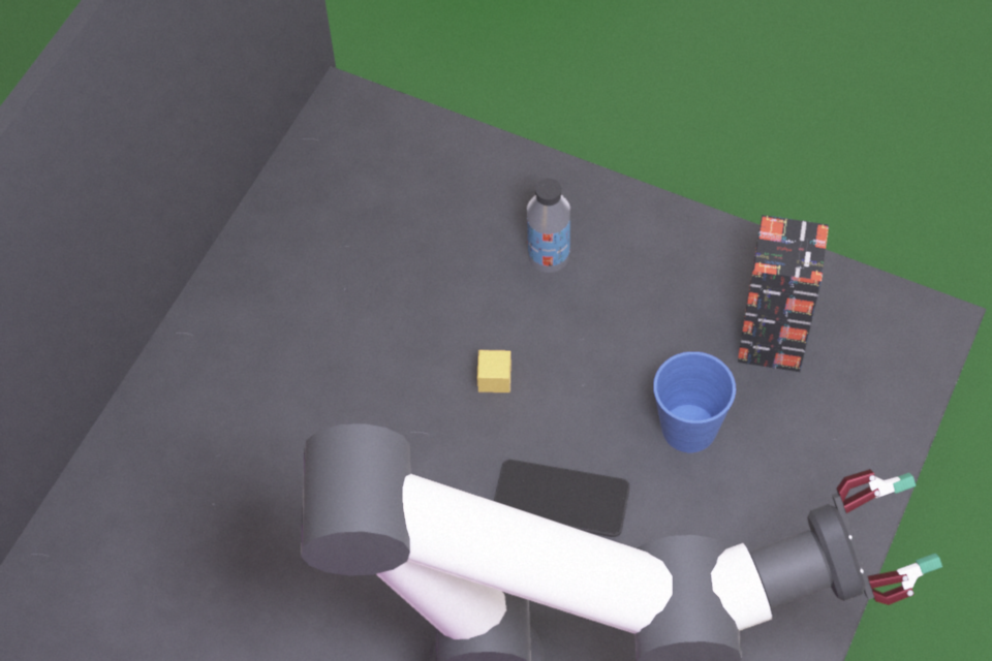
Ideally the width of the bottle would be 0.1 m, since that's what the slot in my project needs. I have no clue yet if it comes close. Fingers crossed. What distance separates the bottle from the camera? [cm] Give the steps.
Real span ≈ 5.0 cm
Opposite edges: (527, 225), (569, 225)
Span in pixels = 569 - 527 = 42 px
Focal length ≈ 1840 px
Depth = focal length * real span / span in pixels = 1840 * 5.0 / 42 = 219.0 cm
